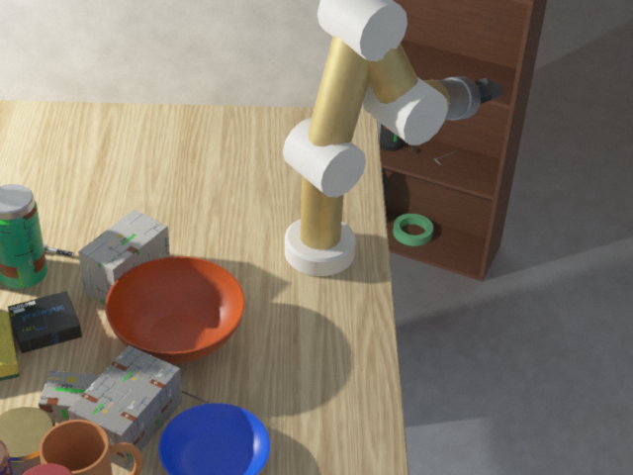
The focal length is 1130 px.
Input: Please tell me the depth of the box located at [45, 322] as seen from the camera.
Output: Estimated at 1.51 meters.
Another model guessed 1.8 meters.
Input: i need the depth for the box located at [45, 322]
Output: Maybe 1.51 meters.
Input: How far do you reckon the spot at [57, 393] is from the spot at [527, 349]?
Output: Roughly 1.59 meters in a straight line.
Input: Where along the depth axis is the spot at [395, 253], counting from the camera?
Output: Approximately 3.02 meters.
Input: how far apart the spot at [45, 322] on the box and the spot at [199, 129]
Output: About 0.52 meters.
